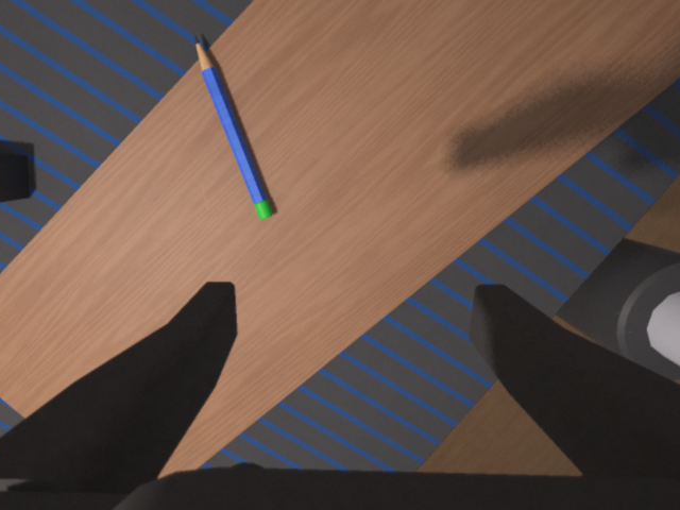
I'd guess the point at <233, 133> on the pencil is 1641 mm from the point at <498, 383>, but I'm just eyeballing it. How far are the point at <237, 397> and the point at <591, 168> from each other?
309 mm.

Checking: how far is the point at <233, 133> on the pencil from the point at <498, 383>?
1303 mm.

